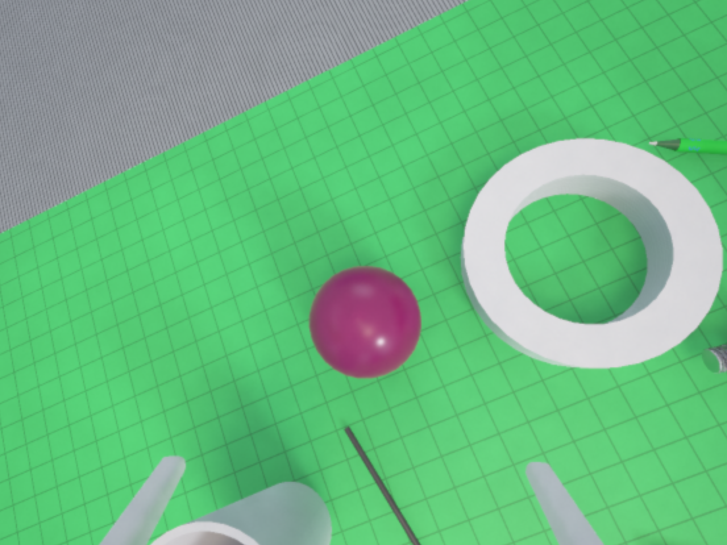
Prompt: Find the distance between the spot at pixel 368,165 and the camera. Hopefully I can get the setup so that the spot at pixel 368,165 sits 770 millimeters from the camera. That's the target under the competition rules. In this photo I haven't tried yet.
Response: The camera is separated from the spot at pixel 368,165 by 254 millimeters.

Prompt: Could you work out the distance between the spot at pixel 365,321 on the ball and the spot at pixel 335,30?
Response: The spot at pixel 365,321 on the ball and the spot at pixel 335,30 are 1469 millimeters apart.

